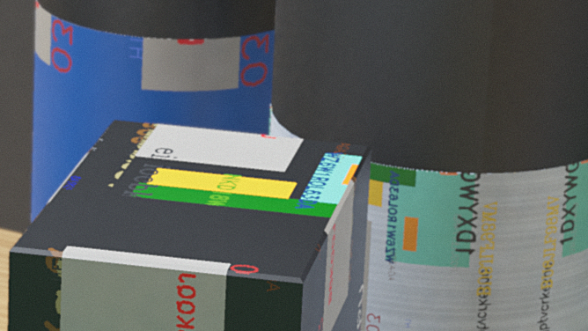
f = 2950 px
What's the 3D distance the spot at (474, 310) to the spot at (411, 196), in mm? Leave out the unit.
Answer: 32
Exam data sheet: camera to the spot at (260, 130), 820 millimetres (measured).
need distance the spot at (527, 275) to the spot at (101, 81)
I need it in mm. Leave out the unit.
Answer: 158
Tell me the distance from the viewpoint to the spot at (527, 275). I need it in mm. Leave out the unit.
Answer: 704
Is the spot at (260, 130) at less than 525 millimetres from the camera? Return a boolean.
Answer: false
